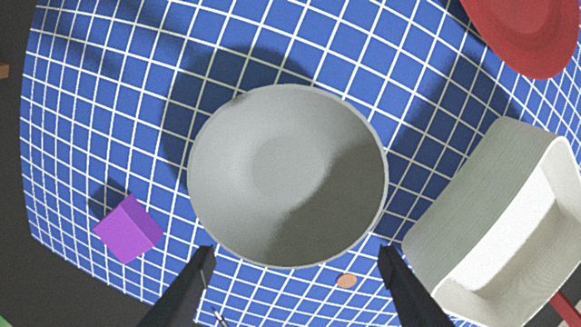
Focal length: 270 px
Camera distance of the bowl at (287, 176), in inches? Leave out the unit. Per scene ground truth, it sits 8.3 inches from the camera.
8.3

